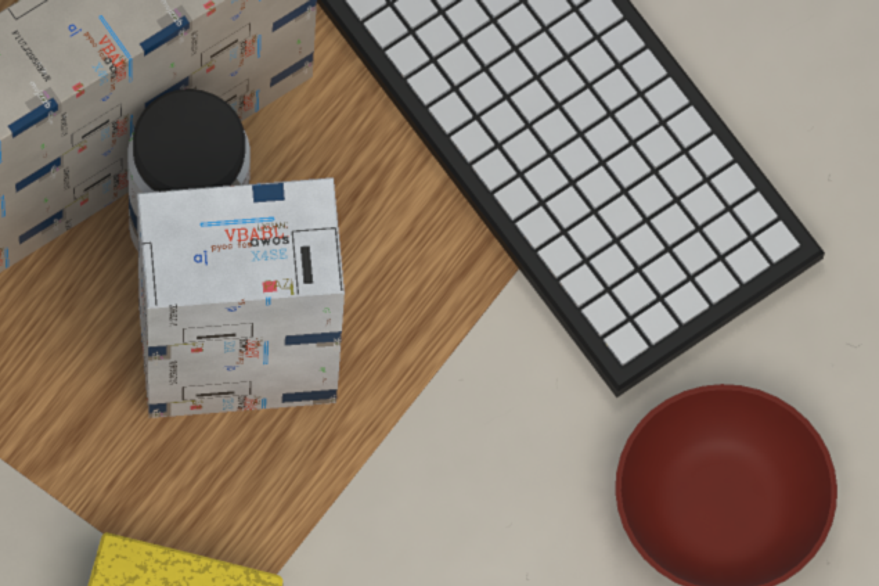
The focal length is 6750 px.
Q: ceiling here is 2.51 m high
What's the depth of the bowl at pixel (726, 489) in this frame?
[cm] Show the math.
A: Actual span ~ 11.0 cm
Opposite edges: (649, 412), (803, 567)
Apparent span = sqrt((803 - 649)**2 + (567 - 412)**2) = 218 px
Depth = focal length * actual span / apparent span = 6750 * 11.0 / 218 = 340.6 cm
